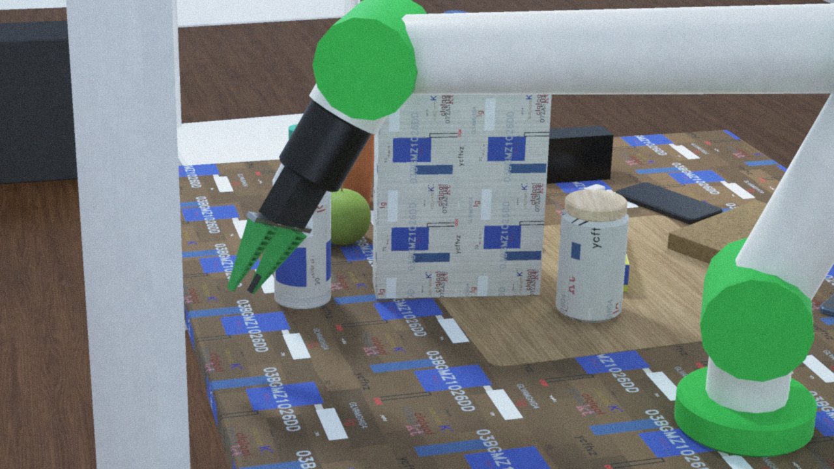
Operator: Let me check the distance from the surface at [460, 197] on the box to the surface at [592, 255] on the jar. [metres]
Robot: 0.17 m
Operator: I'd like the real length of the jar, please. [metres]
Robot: 0.15 m
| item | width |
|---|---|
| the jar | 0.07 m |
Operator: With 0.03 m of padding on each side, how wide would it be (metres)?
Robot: 0.13 m
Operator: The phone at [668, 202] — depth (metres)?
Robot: 1.93 m
